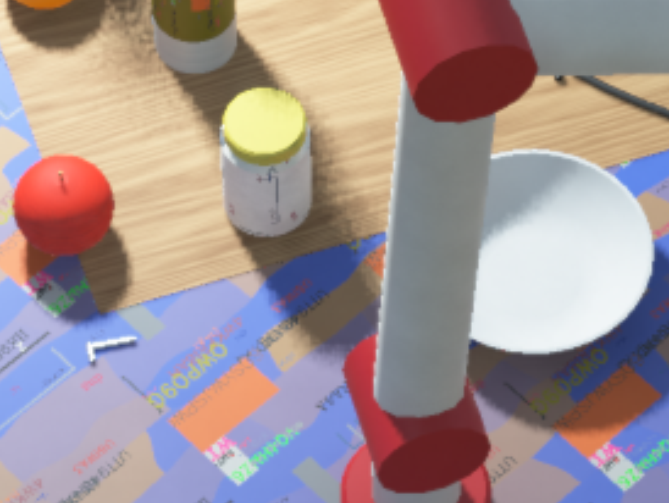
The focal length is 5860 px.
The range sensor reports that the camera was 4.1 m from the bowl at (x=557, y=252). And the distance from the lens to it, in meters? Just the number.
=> 4.1
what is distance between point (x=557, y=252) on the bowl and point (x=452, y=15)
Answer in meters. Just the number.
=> 0.65
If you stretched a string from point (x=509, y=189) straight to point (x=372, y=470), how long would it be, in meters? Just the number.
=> 0.27
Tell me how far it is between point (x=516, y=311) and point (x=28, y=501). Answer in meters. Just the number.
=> 0.37
